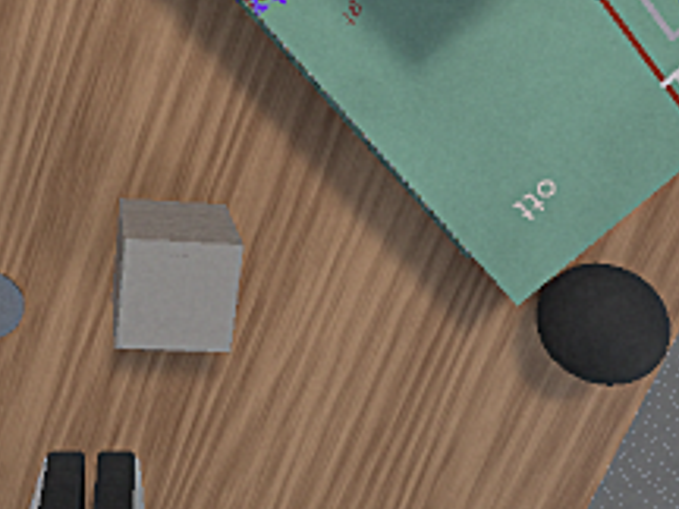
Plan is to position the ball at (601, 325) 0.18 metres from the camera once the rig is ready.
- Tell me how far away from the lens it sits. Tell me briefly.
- Somewhere near 0.286 metres.
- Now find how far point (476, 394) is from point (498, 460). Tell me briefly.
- Around 0.031 metres, point to point.
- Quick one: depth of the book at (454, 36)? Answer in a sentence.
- The book at (454, 36) sits about 0.233 metres away.
